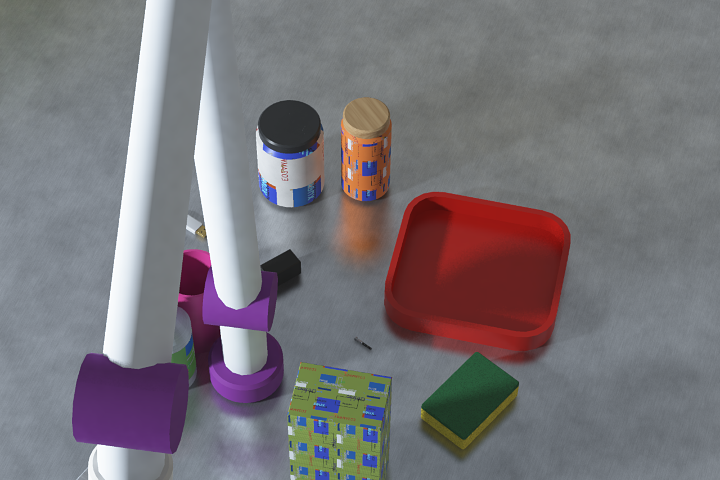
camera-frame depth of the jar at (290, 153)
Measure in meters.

2.08

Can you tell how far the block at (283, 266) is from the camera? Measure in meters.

2.08

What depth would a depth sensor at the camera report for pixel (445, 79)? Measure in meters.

2.3

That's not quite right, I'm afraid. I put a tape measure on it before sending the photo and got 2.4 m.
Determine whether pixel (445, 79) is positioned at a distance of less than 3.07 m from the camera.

Yep

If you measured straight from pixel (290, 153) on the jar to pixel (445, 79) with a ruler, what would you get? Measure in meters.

0.32

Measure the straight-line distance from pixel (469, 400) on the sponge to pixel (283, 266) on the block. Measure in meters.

0.3

